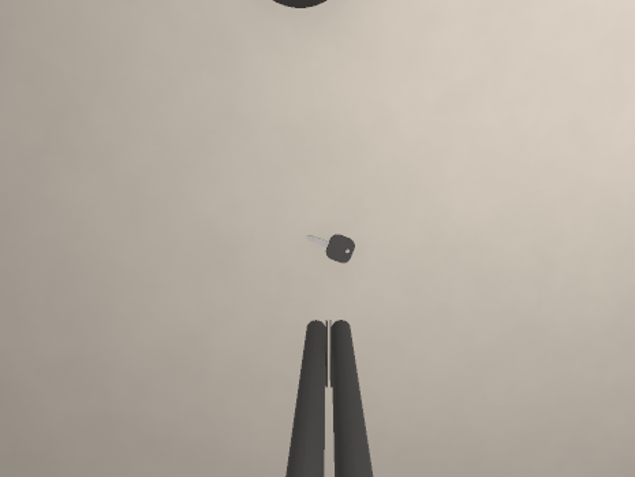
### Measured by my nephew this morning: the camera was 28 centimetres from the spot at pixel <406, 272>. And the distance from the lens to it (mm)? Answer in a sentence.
That's 280 millimeters.

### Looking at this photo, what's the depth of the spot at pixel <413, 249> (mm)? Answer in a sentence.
The camera is 277 millimeters from the spot at pixel <413, 249>.

